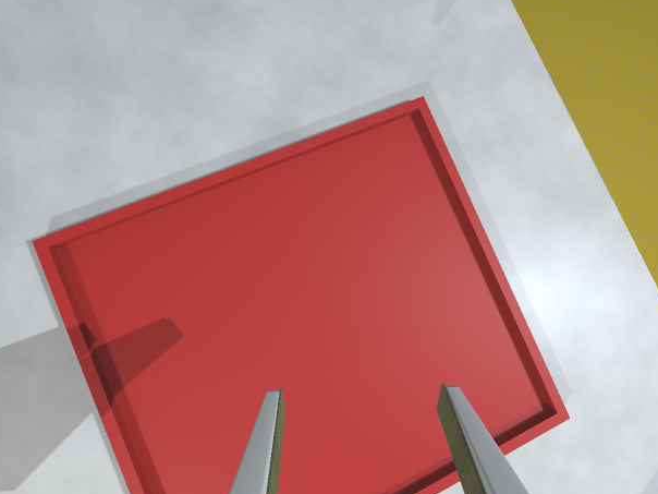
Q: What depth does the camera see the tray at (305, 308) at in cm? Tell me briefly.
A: Its depth is about 23.7 cm.
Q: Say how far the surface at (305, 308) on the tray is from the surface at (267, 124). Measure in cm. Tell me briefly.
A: Approximately 14.2 cm.
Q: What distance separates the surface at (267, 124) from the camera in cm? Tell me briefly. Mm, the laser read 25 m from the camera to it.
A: Roughly 25 cm. The 25 m figure must have the wrong number or unit.
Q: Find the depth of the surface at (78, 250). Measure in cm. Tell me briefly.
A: About 22.2 cm from the camera.
